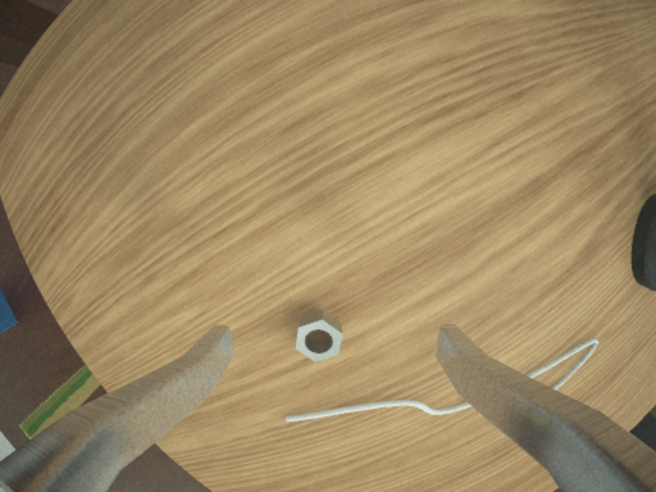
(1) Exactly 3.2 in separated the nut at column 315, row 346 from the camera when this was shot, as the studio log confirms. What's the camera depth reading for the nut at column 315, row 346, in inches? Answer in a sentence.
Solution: No need to estimate: it's 3.2 in.
